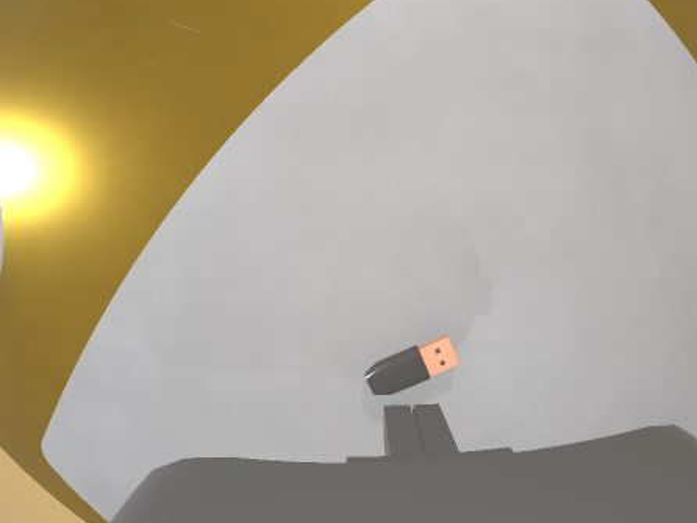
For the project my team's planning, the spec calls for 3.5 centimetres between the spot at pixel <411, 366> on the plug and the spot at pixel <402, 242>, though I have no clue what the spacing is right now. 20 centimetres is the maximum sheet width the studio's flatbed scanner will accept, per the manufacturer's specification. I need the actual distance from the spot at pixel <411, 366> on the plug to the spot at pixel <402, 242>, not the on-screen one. 4.5 centimetres
